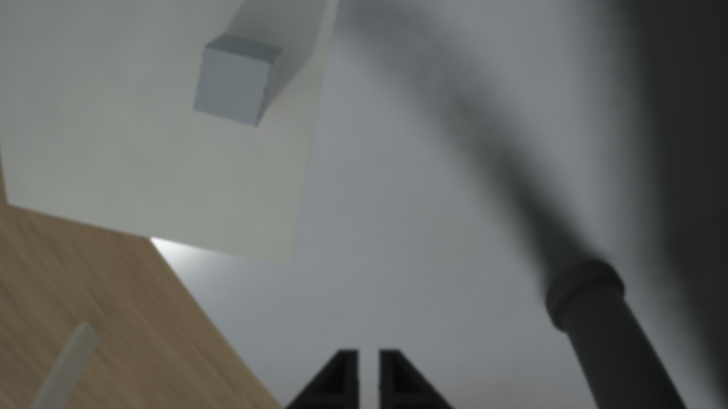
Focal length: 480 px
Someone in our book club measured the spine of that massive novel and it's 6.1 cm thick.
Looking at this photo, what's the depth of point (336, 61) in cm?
36.3

